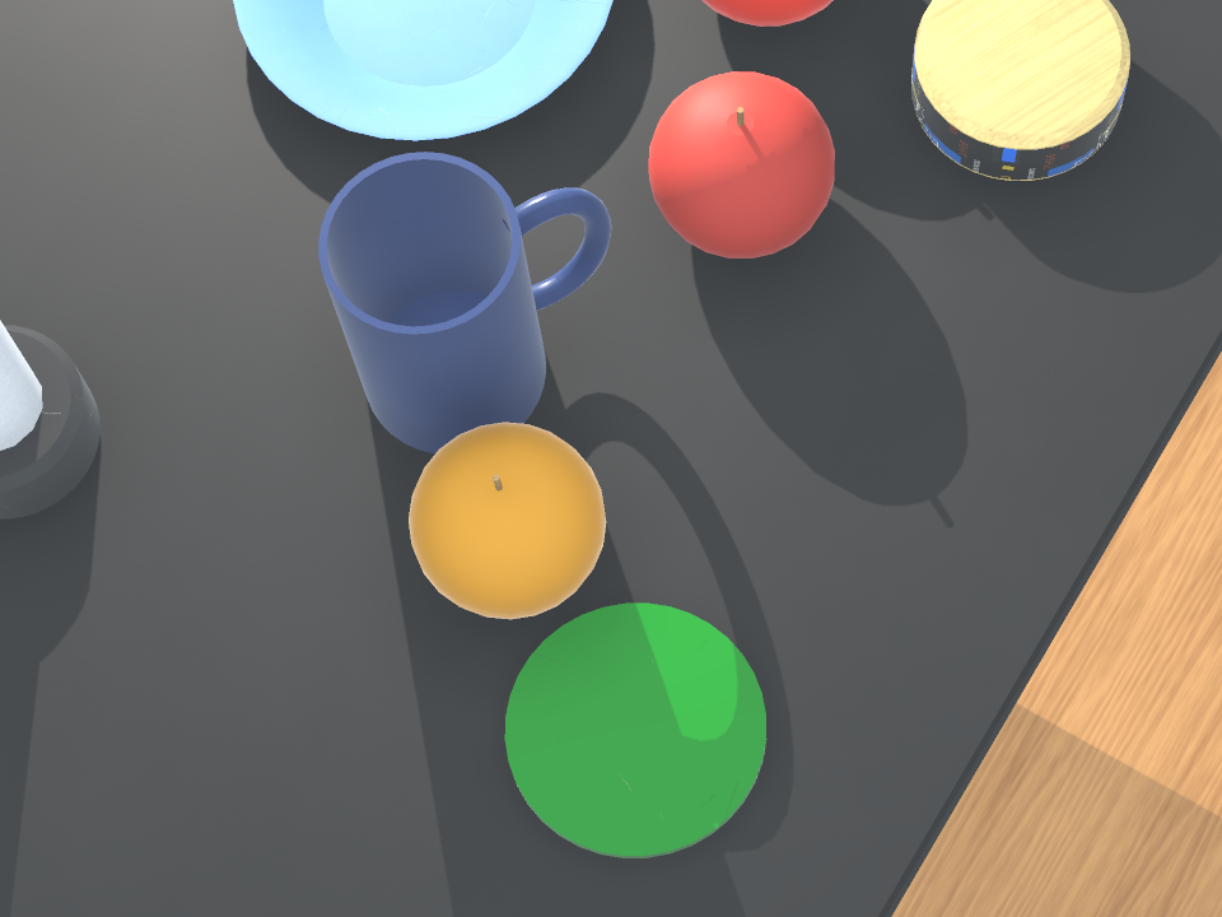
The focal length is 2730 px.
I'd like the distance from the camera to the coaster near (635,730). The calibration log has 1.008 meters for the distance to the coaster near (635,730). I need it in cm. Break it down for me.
Distance from the camera ≈ 100.8 cm (from the question)
So the depth is 100.8 cm.
